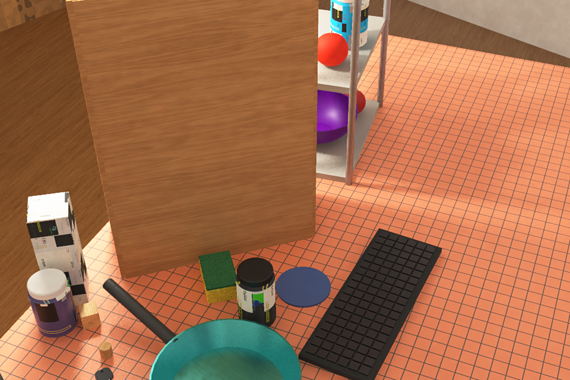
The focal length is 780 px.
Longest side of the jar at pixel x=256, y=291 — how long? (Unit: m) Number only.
0.11
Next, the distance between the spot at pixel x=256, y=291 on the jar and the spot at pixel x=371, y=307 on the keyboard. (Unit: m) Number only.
0.22
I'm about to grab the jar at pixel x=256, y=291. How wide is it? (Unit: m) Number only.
0.06
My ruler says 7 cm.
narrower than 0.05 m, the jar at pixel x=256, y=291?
no
